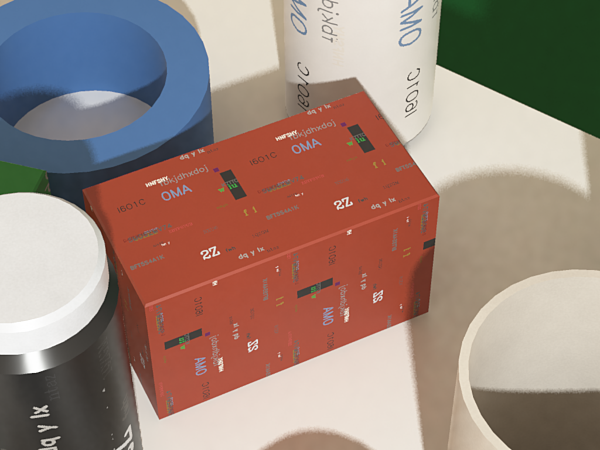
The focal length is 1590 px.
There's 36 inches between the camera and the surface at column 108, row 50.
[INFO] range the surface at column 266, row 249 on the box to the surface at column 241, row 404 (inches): 4
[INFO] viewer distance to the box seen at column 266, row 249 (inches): 29
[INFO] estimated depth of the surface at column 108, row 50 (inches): 36
